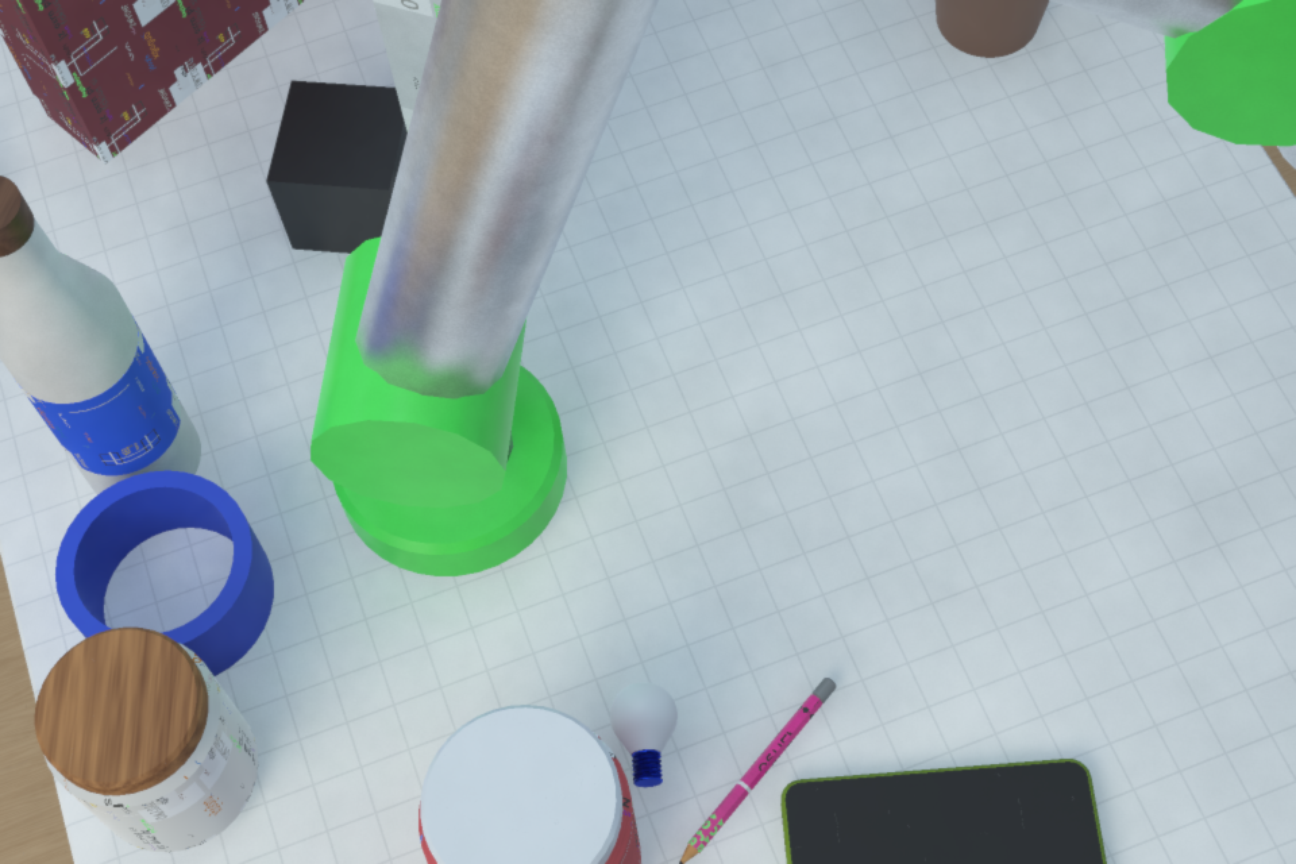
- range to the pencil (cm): 87.9
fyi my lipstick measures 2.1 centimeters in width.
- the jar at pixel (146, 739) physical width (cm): 7.6
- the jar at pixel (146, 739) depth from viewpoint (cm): 80.1
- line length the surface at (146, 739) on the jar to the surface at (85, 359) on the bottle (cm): 17
